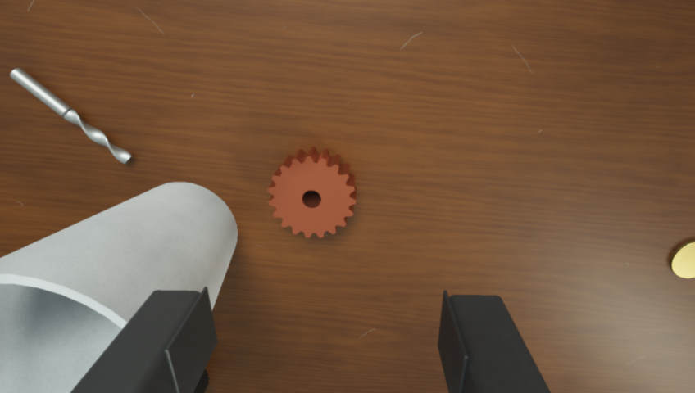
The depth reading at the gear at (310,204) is 18.5 centimetres.
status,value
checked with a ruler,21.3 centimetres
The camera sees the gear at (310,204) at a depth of 21.3 centimetres.
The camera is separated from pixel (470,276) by 24.6 centimetres.
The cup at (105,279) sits 12.5 centimetres from the camera.
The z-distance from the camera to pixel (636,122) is 20.5 centimetres.
